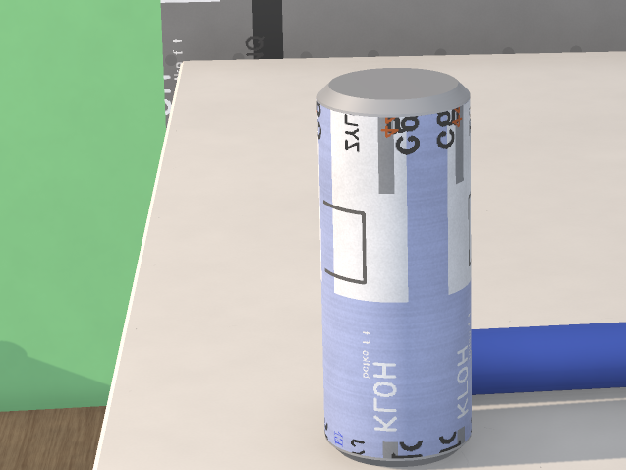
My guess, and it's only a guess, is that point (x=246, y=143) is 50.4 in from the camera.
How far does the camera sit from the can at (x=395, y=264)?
34.7 in

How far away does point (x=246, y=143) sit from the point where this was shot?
51.9 in

